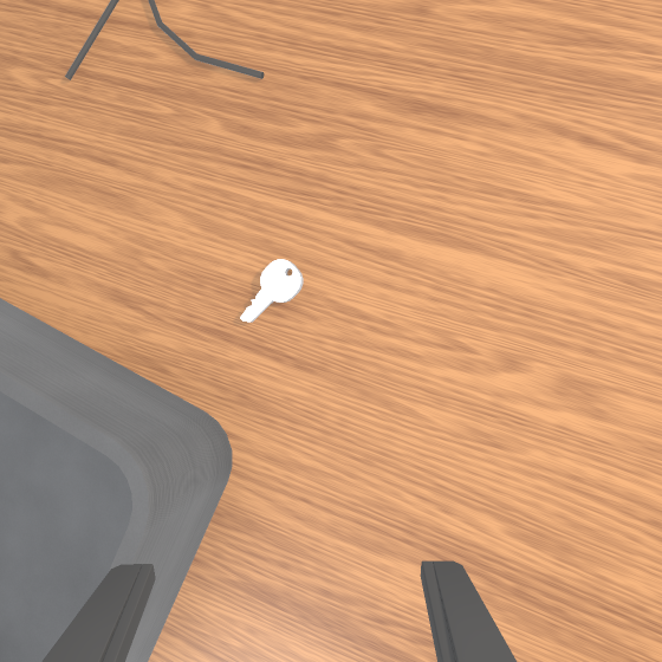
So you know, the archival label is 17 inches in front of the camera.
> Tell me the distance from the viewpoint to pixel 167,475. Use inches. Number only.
8.7
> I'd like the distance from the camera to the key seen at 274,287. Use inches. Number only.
10.6
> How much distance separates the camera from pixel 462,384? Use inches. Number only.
9.9
